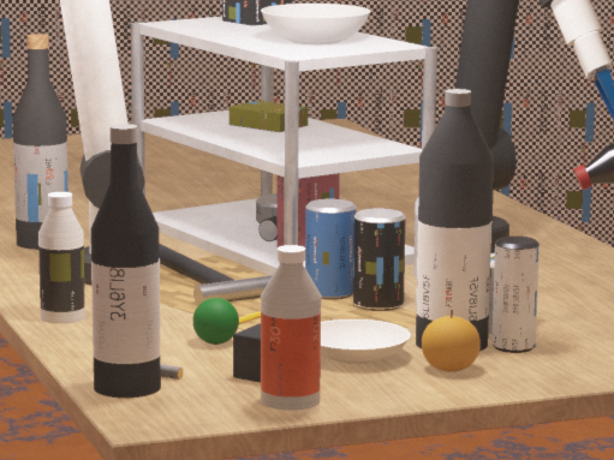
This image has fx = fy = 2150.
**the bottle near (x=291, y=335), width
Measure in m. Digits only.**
0.06

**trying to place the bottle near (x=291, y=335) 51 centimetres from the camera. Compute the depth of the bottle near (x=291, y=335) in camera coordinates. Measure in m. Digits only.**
2.34

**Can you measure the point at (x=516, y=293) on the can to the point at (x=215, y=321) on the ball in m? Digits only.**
0.36

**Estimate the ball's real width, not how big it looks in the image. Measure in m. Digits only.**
0.05

